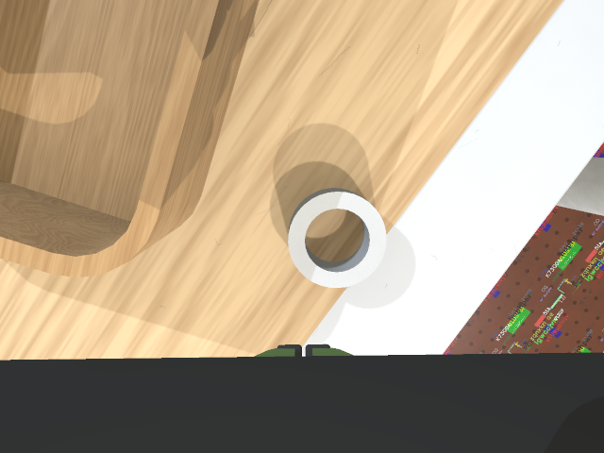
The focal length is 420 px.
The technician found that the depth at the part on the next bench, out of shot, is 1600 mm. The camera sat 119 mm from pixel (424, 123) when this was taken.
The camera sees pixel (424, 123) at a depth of 119 mm.
